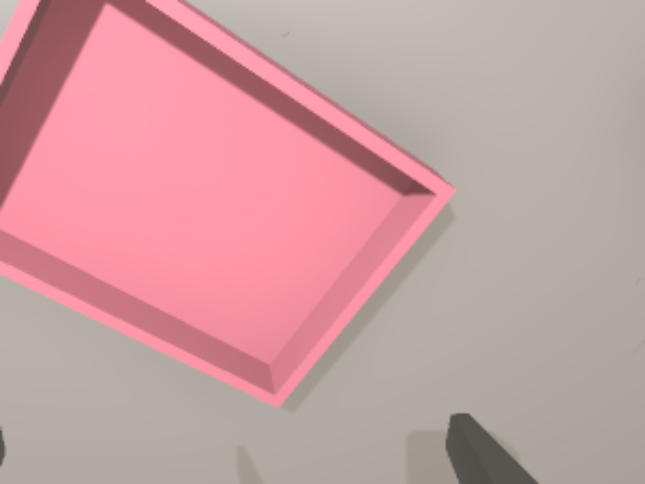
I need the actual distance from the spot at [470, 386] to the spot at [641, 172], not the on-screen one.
108 millimeters

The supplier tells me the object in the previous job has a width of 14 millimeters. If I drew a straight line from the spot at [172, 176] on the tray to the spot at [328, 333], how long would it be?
80 millimeters

